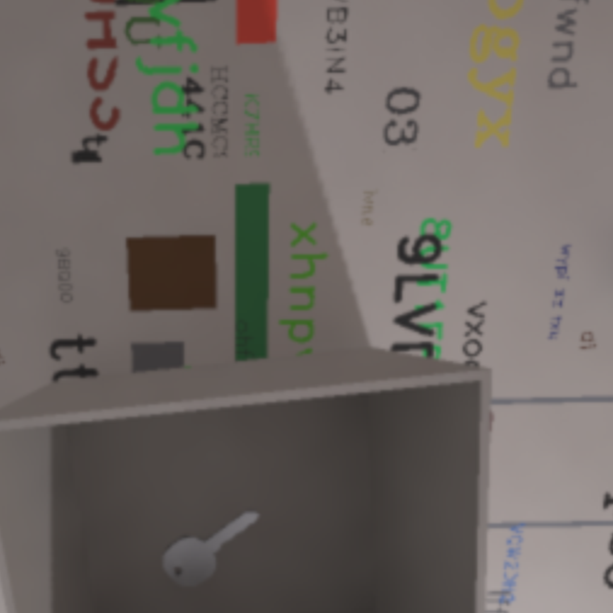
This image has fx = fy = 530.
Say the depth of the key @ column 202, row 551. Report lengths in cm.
20.4 centimetres
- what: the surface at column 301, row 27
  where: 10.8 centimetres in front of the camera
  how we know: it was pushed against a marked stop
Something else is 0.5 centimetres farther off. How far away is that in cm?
11.3 centimetres
